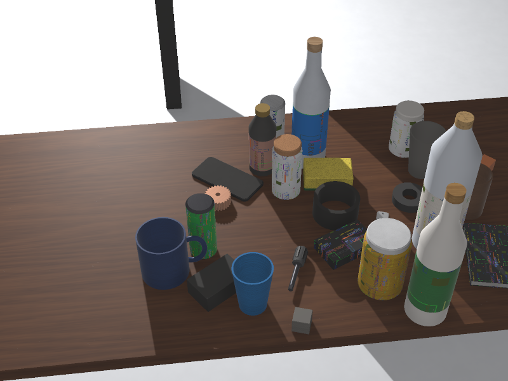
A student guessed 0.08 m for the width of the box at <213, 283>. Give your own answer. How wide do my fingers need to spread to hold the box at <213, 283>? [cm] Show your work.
Depth ≈ 134.1 cm
Edges: (194, 297), (231, 273)
Size in the image = √((231 − 194)² + (297 − 273)²) = 44 px
Focal length ≈ 740 px
Physical size = depth × size in the image ÷ focal length = 134.1 × 44 ÷ 740 = 8.0 cm
